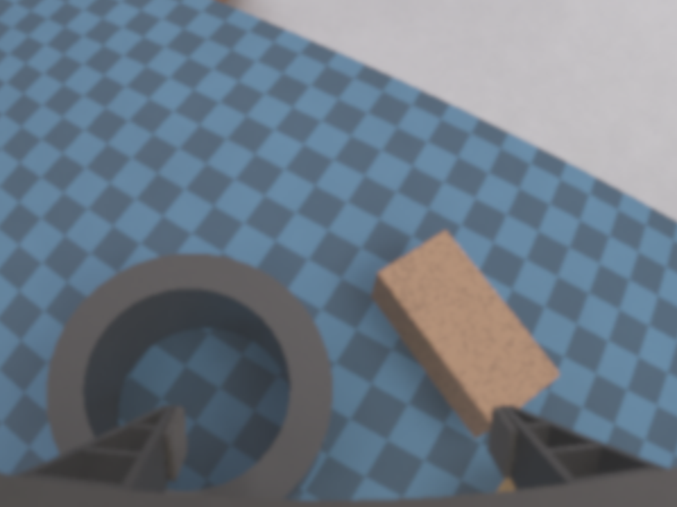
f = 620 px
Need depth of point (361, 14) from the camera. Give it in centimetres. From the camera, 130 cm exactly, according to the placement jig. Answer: 130 cm
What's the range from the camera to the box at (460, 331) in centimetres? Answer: 24 cm
